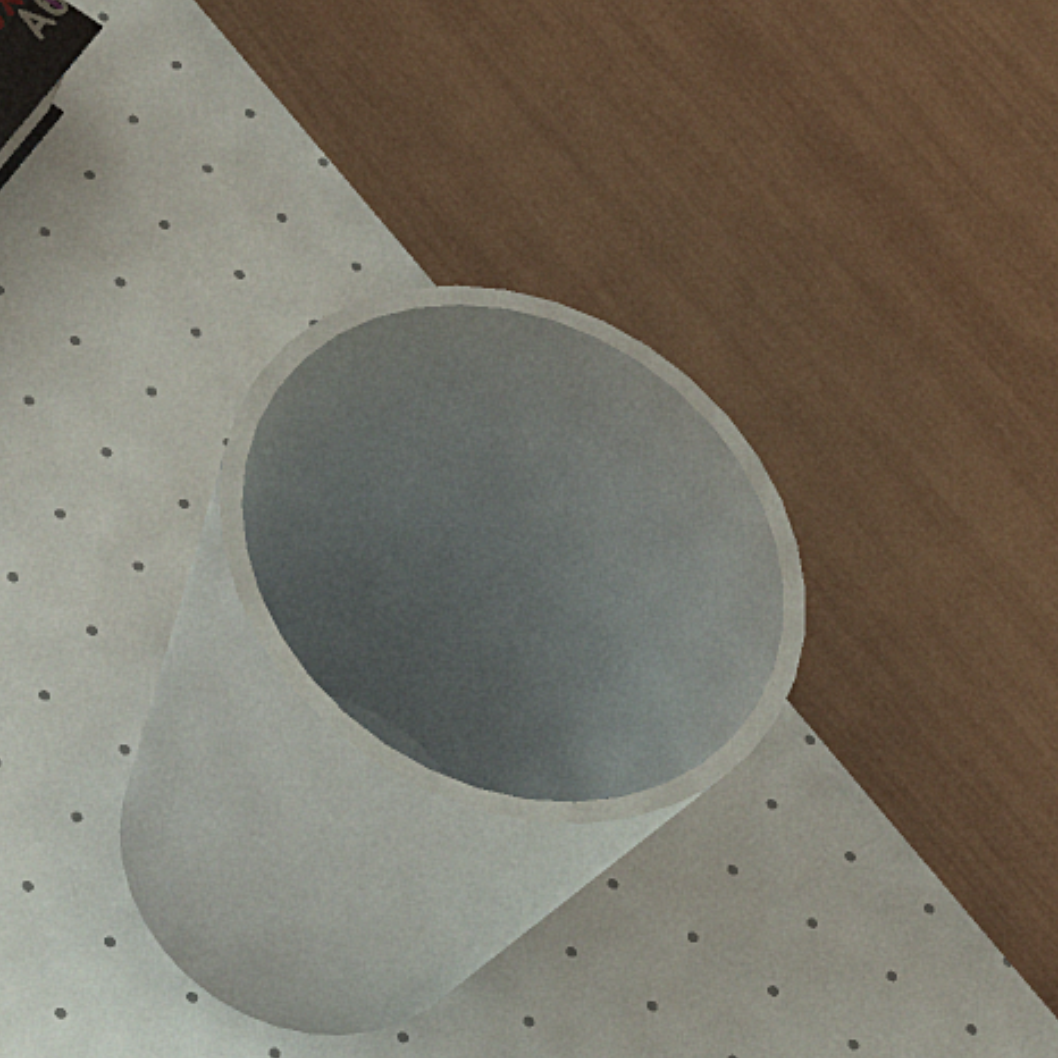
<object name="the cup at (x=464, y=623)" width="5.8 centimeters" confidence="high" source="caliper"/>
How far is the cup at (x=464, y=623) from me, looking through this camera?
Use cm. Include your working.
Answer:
Real size = 5.8 cm (as stated)
Edges: (237, 417), (596, 874)
Size in the image = √((596 - 237)² + (874 - 417)²) = 581 px
Focal length ≈ 4910 px
Distance = focal length · real size / size in the image = 4910 · 5.8 / 581 = 49.0 cm
